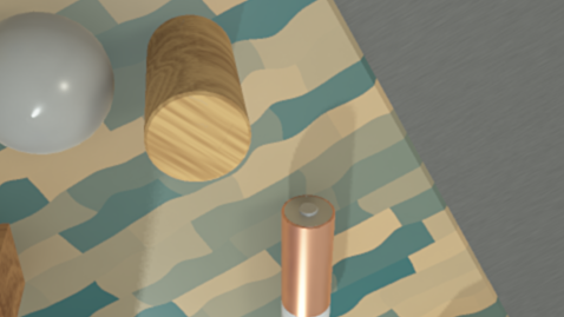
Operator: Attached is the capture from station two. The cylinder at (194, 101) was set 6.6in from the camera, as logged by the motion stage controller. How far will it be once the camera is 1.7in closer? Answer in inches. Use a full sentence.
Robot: That would be 4.9in.
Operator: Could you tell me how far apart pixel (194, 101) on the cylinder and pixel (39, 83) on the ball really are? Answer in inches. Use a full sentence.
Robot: In the real scene, pixel (194, 101) on the cylinder and pixel (39, 83) on the ball are separated by 1.7in, point to point.
